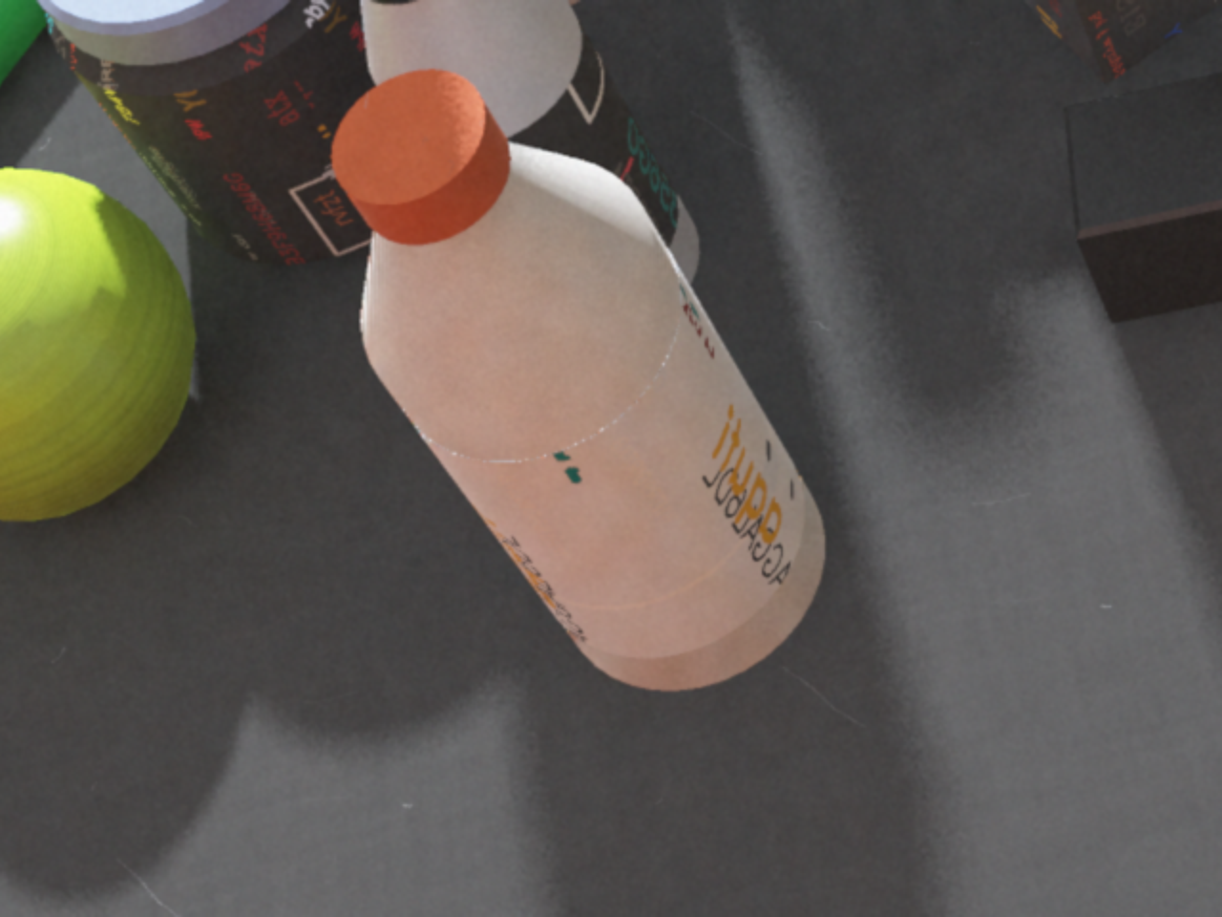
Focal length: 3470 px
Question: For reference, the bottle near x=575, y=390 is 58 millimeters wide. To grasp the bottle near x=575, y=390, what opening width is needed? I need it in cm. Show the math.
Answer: True size ≈ 5.8 cm, as given
Answer: 5.8 cm
